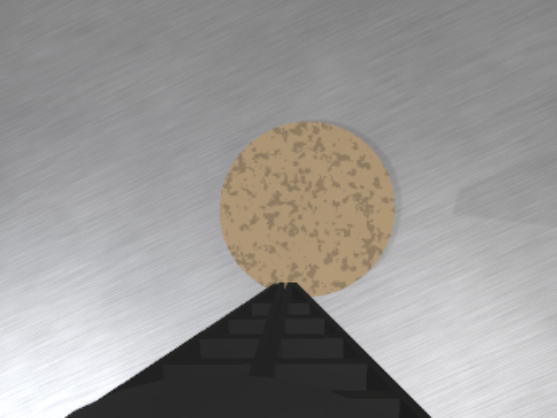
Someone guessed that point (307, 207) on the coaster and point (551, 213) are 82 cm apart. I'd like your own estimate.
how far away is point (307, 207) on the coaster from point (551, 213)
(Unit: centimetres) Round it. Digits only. 11
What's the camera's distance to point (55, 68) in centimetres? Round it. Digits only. 24
